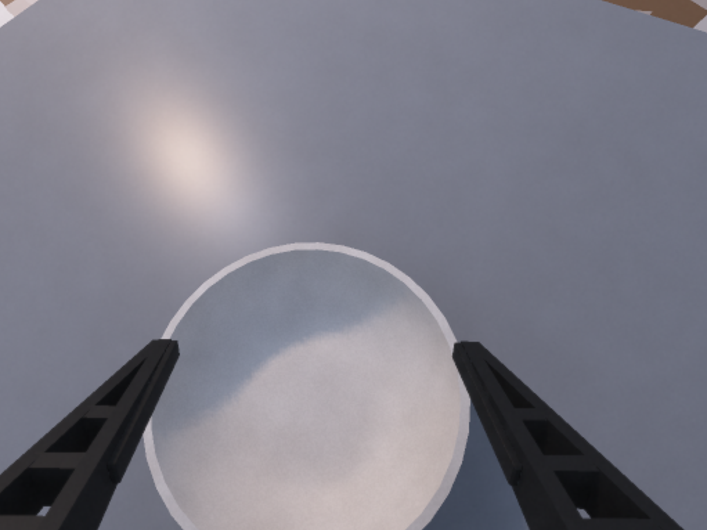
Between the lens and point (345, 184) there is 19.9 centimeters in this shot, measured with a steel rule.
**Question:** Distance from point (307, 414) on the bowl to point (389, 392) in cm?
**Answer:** 3

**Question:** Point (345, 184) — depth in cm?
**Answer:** 19.9

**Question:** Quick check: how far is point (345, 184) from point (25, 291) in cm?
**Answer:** 14.8

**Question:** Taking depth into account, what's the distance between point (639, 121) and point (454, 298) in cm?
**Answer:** 12.5

